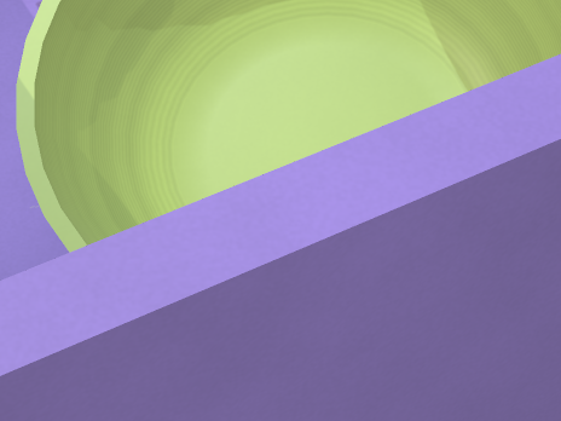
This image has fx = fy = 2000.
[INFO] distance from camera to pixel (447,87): 0.357 m
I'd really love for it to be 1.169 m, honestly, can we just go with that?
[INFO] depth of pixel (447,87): 0.357 m
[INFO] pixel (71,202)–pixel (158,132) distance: 0.029 m
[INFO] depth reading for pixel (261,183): 0.228 m
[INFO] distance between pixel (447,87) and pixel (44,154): 0.074 m
